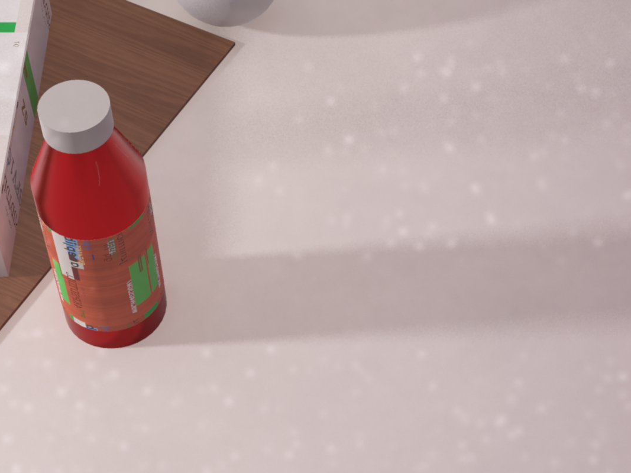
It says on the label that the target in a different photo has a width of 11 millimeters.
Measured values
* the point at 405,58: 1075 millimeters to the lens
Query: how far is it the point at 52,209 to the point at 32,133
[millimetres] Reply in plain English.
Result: Straight-line distance, the point at 52,209 to the point at 32,133: 237 millimeters.
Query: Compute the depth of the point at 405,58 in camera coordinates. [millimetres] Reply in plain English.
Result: The camera sees the point at 405,58 at a depth of 1075 millimeters.
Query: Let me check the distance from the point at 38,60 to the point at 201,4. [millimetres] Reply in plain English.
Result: A string stretched from the point at 38,60 to the point at 201,4 would measure 133 millimeters.
